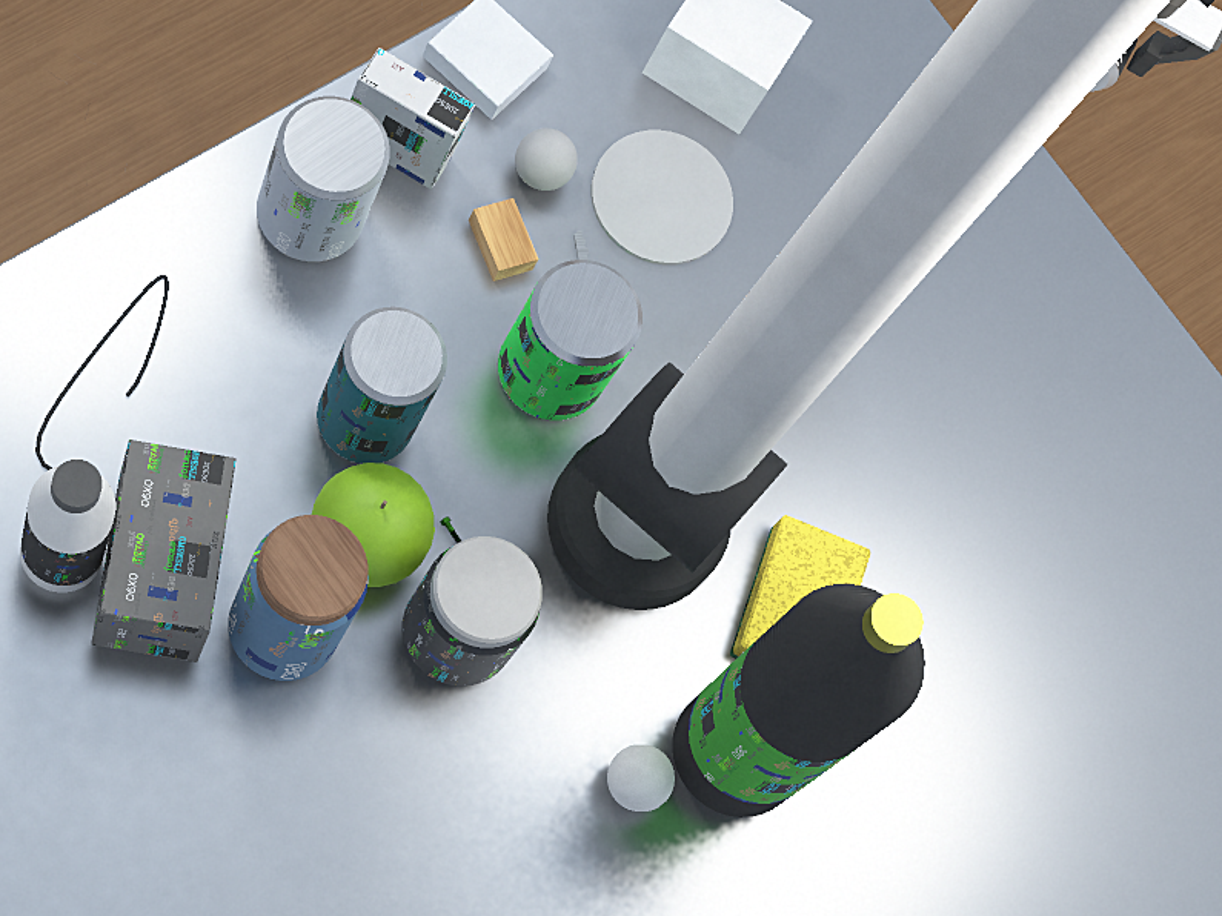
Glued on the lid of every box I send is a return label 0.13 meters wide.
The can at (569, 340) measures 0.07 meters across.
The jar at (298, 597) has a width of 0.07 meters.
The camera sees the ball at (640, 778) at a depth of 1.81 meters.
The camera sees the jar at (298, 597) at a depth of 1.72 meters.
